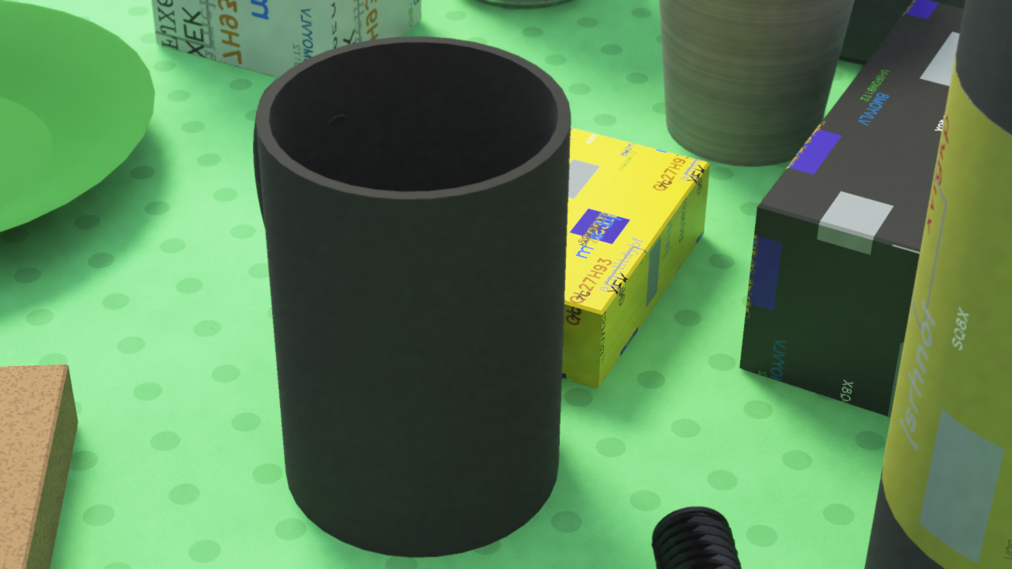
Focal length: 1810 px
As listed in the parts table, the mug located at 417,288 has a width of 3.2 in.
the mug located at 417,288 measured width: 3.2 in
